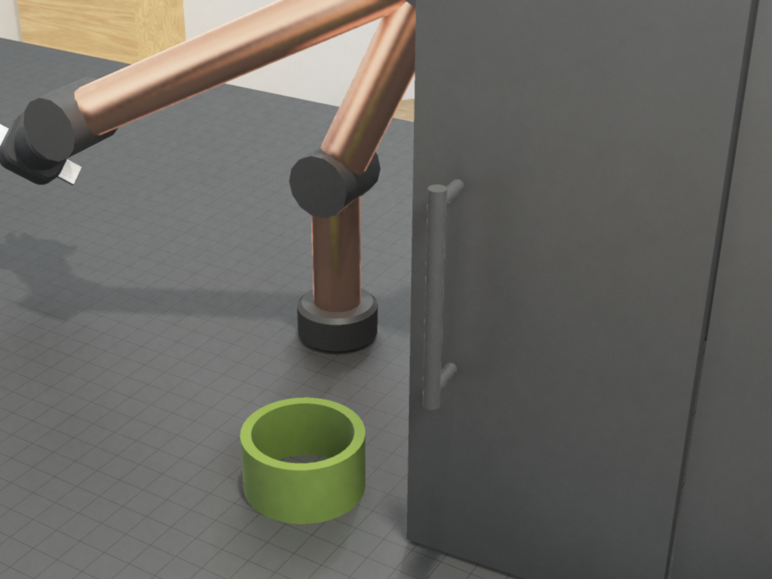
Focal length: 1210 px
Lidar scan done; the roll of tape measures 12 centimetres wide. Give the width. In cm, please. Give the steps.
Real span ≈ 12.0 cm (from the question)
There's nothing to calculate: the width is 12.0 cm.
